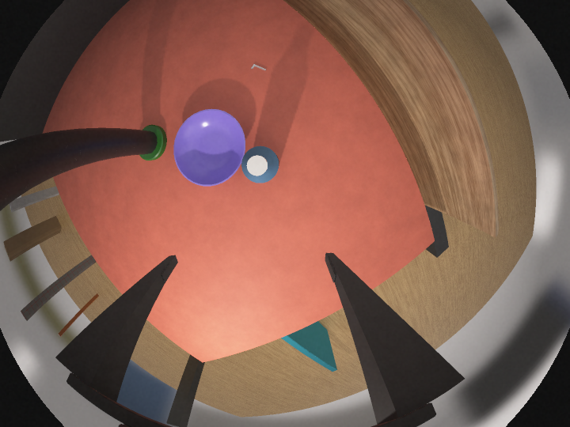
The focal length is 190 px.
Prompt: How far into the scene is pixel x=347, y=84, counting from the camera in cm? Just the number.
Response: 35.5

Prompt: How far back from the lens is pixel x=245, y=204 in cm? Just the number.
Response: 43.1

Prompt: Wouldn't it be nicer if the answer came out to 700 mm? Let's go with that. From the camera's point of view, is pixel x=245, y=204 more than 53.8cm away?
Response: no

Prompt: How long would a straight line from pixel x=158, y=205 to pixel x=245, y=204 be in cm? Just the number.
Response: 23.9

